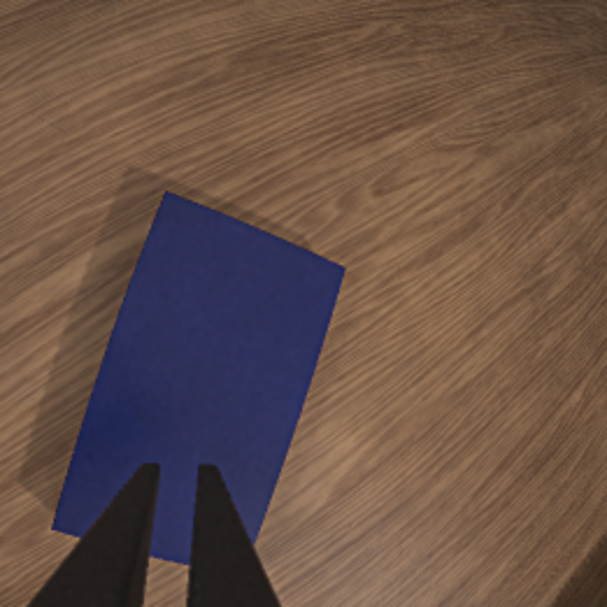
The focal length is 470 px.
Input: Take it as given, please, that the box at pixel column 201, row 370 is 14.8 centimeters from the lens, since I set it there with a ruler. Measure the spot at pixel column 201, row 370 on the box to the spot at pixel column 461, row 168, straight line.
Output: 16.6 centimeters.
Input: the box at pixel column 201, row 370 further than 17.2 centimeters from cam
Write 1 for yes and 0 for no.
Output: 0
